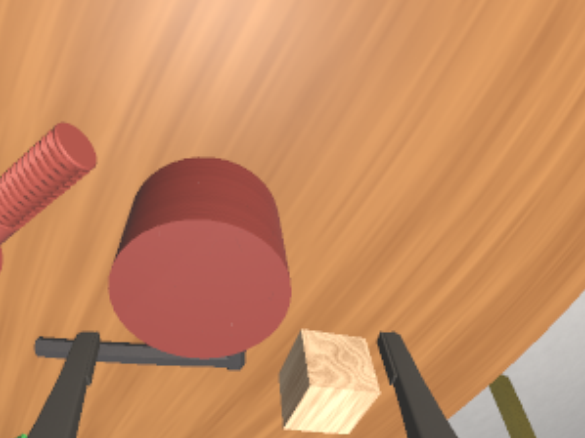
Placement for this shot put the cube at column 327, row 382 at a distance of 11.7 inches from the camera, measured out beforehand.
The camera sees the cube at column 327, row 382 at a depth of 11.7 inches.
